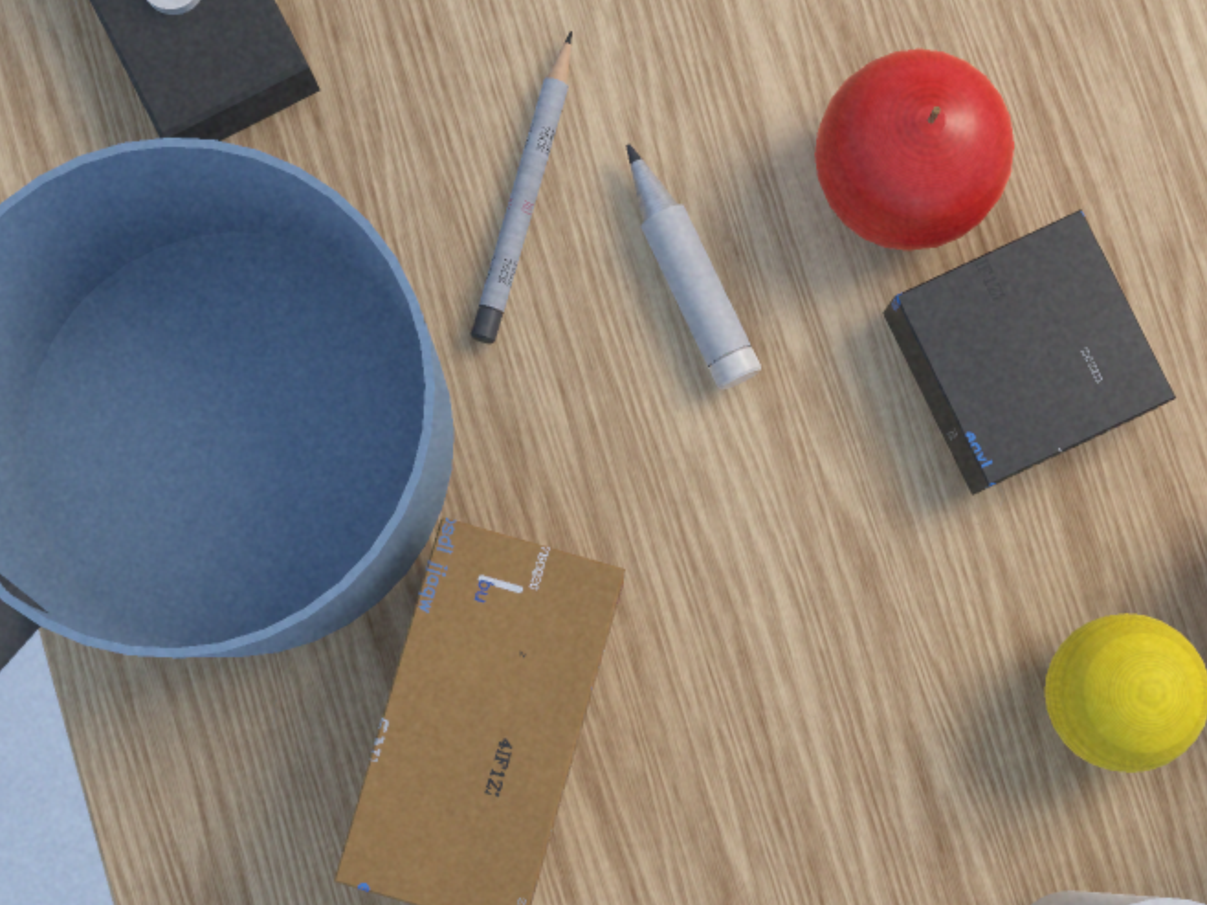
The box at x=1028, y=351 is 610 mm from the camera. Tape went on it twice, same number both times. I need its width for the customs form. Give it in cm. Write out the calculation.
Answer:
Distance = 61.0 cm (your figure)
Edges: (925, 399), (1126, 304)
Size in pixels = √((1126 − 925)² + (399 − 304)²) = 222 px
Focal length ≈ 1650 px
Physical size = distance × size in pixels / focal length = 61.0 × 222 / 1650 = 8.2 cm
